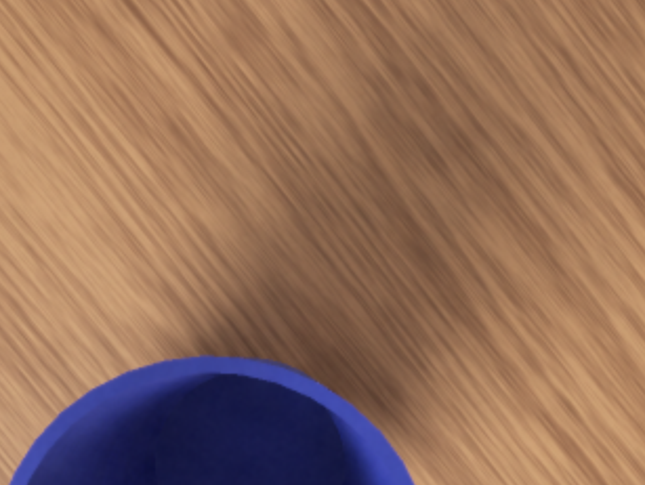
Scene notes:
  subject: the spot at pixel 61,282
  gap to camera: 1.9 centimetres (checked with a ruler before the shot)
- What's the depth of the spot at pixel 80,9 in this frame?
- 24.5 centimetres.
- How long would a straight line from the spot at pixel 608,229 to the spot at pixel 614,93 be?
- 3.6 centimetres.
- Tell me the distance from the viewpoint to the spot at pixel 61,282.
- 1.9 centimetres can't be right. It looks like about 24.6 centimetres.
